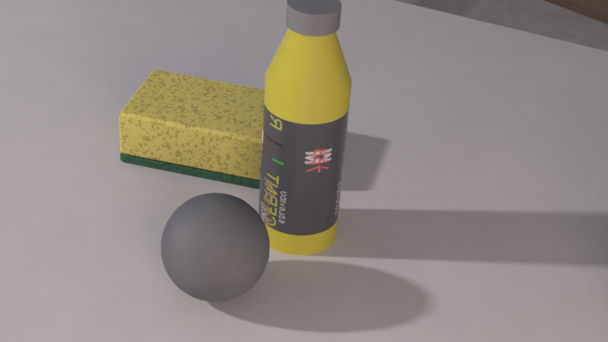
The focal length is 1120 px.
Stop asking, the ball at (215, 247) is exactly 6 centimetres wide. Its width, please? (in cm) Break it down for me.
Actual size = 6.0 cm (from the question)
There's nothing to calculate: the width is 6.0 cm.
